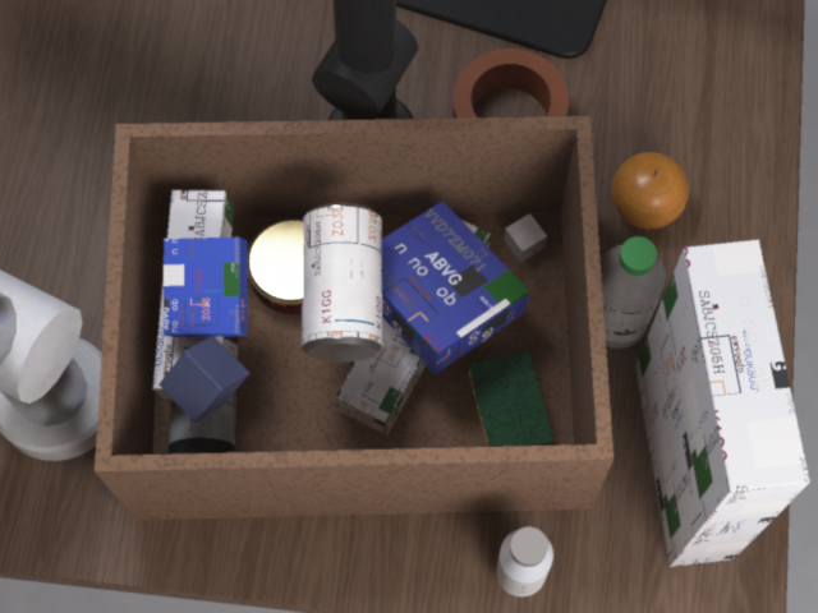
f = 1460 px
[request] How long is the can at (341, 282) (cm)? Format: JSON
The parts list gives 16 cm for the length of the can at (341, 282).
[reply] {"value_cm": 16}
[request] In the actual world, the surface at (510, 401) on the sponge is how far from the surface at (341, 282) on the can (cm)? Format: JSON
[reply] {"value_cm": 24.9}
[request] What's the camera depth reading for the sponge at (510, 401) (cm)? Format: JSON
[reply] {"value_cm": 159}
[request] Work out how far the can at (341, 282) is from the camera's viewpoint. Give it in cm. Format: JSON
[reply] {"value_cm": 146.4}
